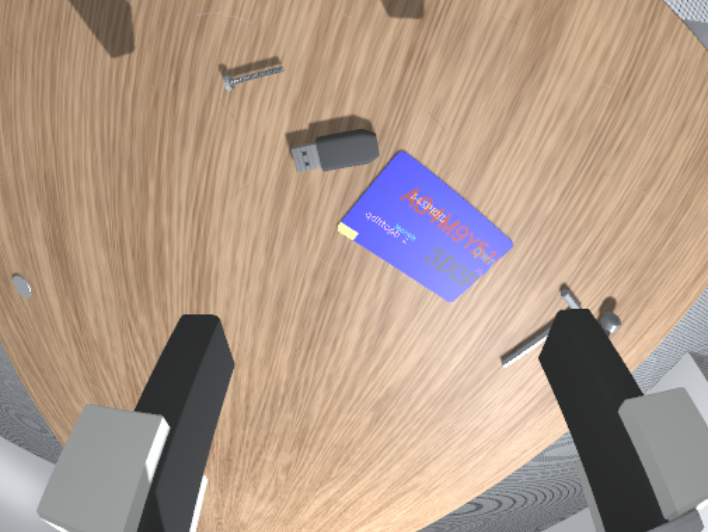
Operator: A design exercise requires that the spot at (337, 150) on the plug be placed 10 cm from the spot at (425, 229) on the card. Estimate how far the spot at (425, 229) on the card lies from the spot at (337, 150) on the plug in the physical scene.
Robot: 6.3 cm
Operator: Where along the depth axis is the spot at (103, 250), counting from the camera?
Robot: 19.5 cm
